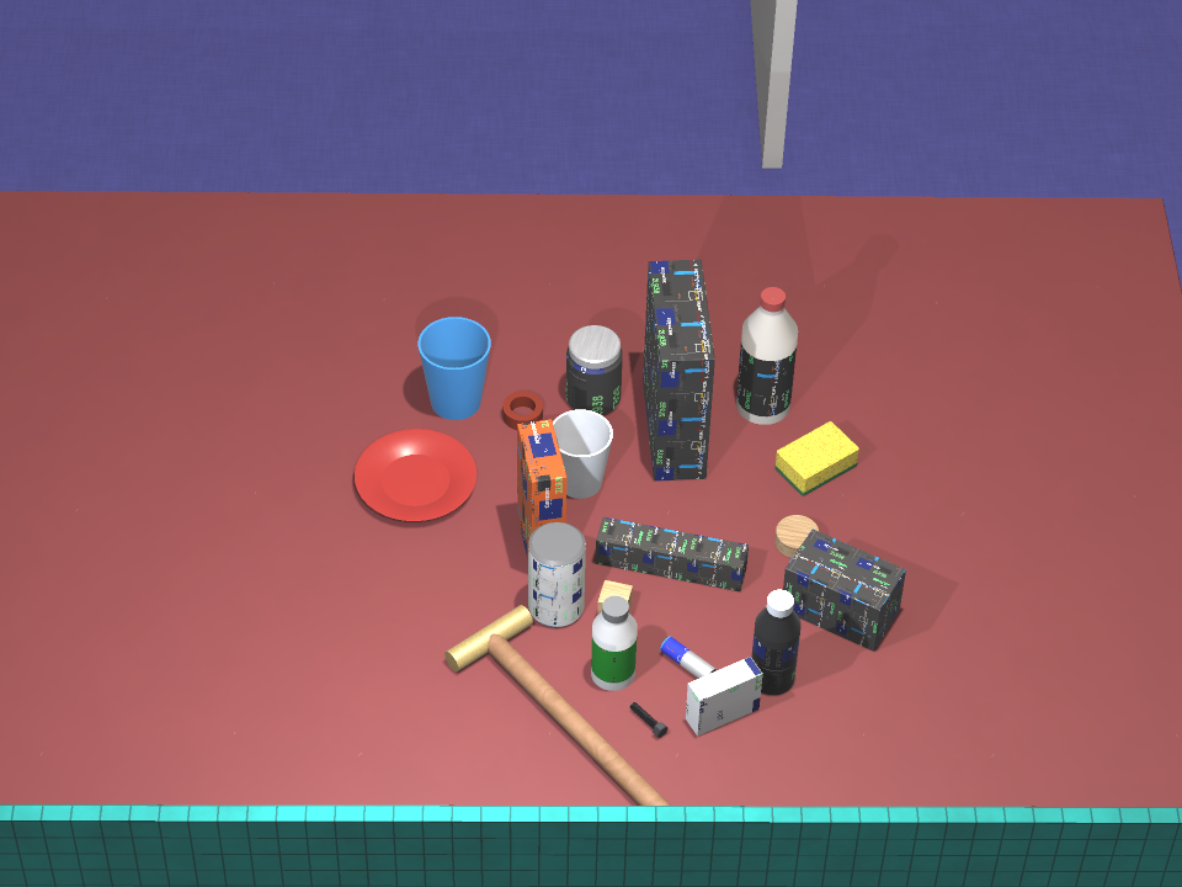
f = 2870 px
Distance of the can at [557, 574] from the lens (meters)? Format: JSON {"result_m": 3.31}
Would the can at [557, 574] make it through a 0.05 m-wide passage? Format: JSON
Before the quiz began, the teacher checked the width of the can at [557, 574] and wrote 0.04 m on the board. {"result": true}
